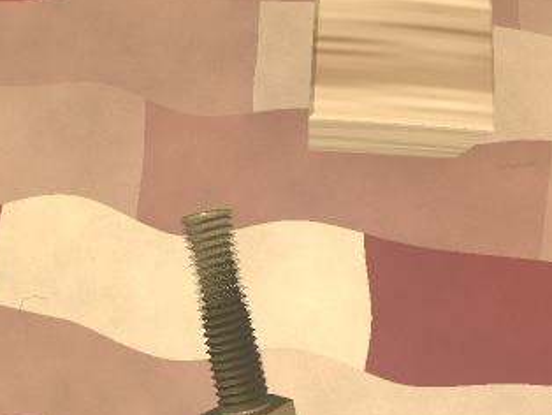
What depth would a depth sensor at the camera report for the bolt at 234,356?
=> 15.4cm
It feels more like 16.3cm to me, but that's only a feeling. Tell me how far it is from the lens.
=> 15.4cm
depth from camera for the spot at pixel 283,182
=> 17.6cm
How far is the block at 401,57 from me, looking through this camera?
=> 13cm
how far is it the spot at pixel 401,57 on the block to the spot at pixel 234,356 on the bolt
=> 9.2cm
